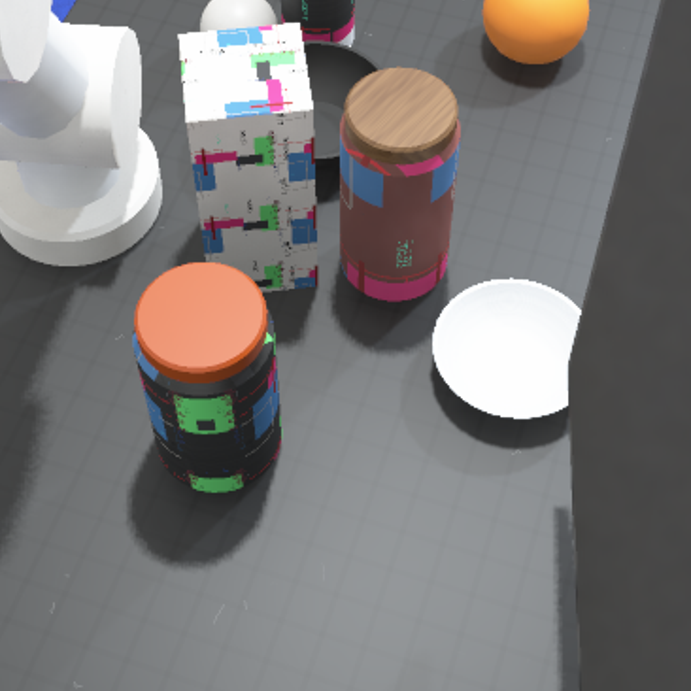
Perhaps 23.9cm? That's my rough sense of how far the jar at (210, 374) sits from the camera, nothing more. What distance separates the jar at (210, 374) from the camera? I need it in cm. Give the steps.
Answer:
Actual size: about 7.3 cm
Endpoints: (143, 392), (274, 362)
Size in the image = sqrt((274 - 143)^2 + (392 - 362)^2) = 134 px
Focal length: about 1380 px
Depth = focal length * actual size / size in the image = 1380 * 7.3 / 134 = 75.2 cm
